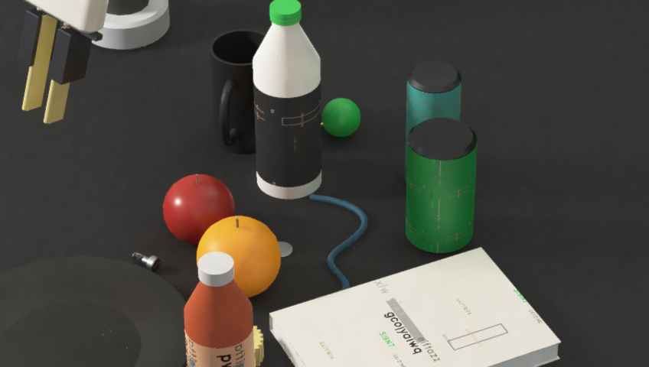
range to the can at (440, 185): 1.9 m
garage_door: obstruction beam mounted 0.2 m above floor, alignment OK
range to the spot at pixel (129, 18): 2.3 m
